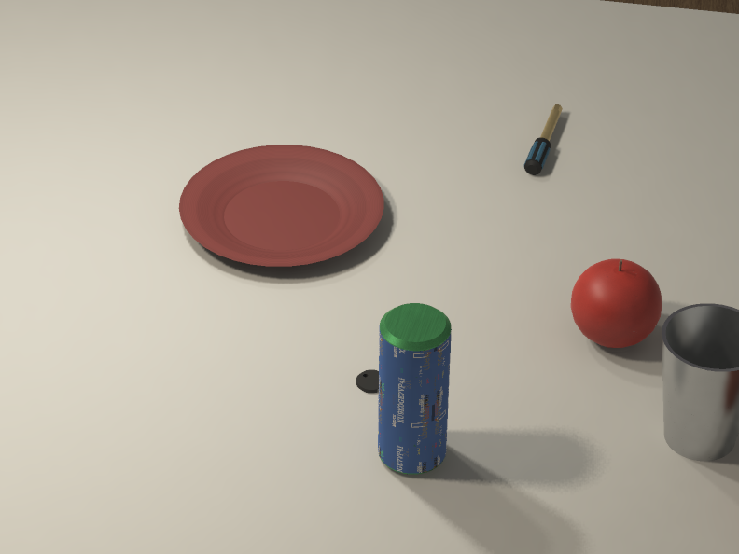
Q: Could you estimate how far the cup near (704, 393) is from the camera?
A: about 4.8 ft
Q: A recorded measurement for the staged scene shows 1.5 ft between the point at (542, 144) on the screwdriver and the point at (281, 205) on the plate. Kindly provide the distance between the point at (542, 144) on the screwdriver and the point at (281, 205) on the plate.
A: 1.5 ft
